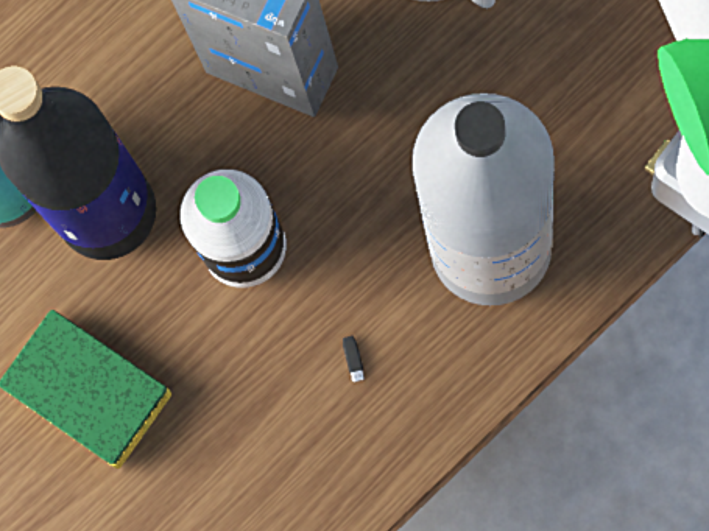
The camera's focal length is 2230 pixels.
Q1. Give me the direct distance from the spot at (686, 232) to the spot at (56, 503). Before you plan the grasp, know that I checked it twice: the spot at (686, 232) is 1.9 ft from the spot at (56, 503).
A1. From what you told me, 1.9 ft.

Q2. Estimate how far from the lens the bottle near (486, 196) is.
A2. It's 5.2 ft away.

